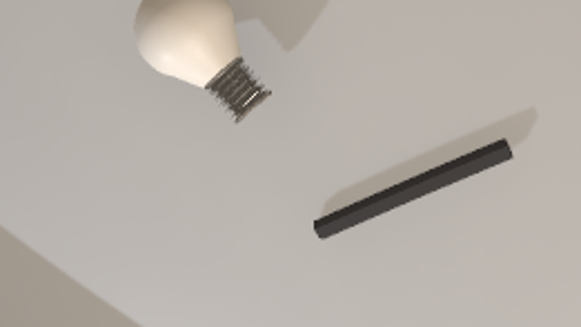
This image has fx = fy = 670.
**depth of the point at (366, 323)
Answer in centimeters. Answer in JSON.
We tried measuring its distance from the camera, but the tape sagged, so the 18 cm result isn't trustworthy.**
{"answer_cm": 26.7}

